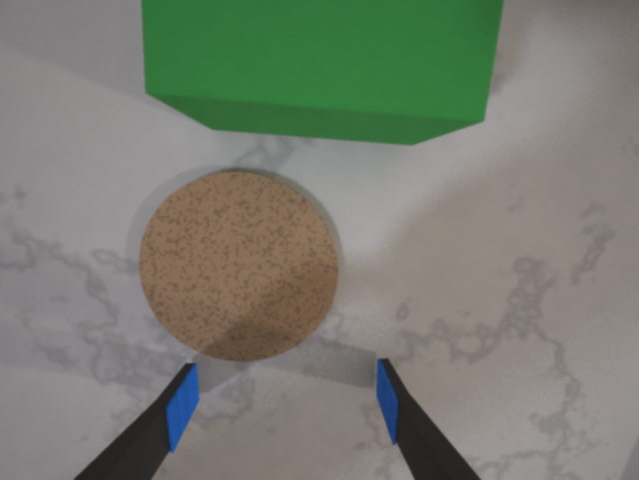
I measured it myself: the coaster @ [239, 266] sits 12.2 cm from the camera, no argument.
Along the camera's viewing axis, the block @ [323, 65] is 6.5 cm out.
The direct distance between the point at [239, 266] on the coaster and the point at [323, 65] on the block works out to 8.3 cm.
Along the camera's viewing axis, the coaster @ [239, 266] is 12.2 cm out.
